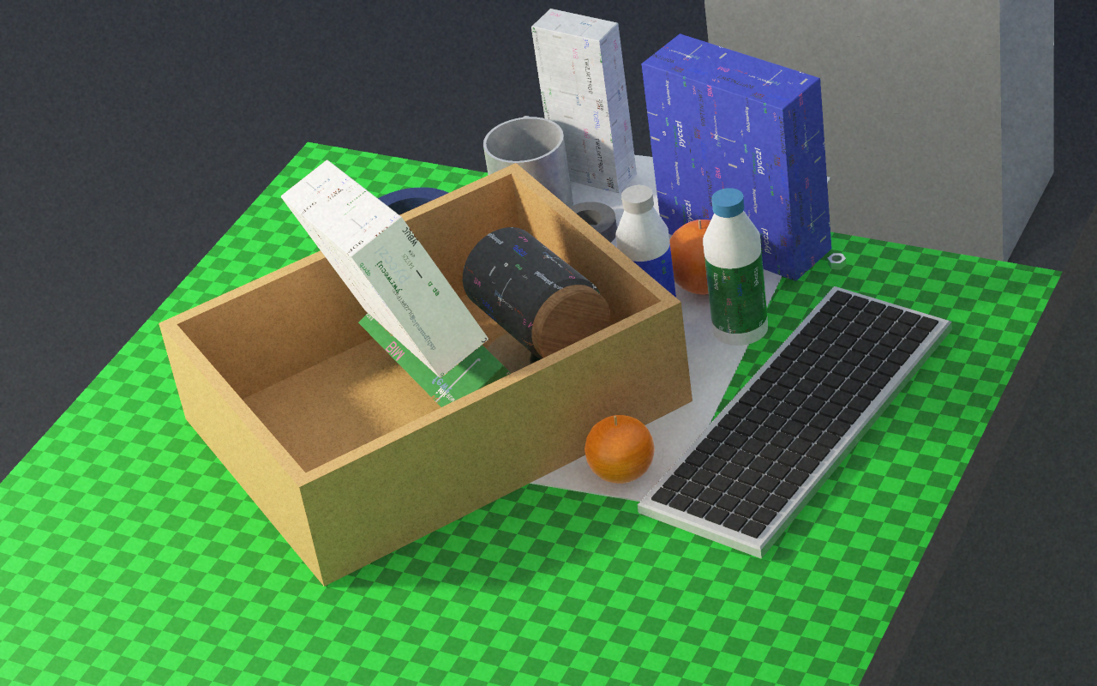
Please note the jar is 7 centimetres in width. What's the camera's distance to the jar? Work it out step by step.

True size ≈ 7.0 cm (from the question)
Edges: (505, 328), (563, 261)
Apparent size = √((563 − 505)² + (328 − 261)²) = 89 px
Focal length ≈ 2470 px
Depth = focal length × true size / apparent size = 2470 × 7.0 / 89 = 194.3 cm
